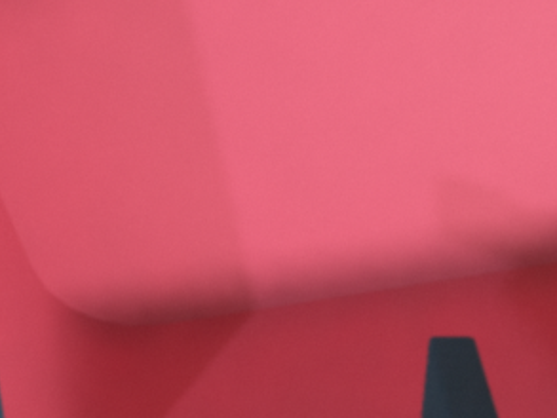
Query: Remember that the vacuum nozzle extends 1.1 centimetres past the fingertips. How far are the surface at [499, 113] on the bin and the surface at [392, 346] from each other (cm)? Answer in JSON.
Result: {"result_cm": 8}
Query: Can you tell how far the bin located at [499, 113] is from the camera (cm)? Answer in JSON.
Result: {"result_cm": 23}
